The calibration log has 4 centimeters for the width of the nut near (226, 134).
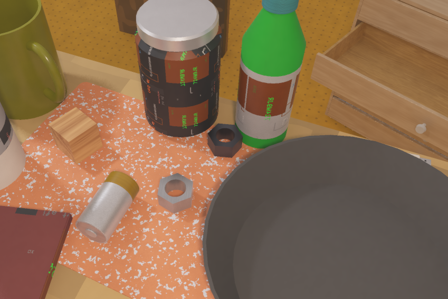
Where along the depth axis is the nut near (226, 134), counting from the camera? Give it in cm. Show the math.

Actual span ≈ 4.0 cm, as given
Endpoints: (207, 139), (242, 142)
Span in pixels = √((242 − 207)² + (142 − 139)²) = 35 px
Focal length ≈ 440 px
Distance from the camera = focal length × actual span / span in pixels = 440 × 4.0 / 35 = 50.3 cm
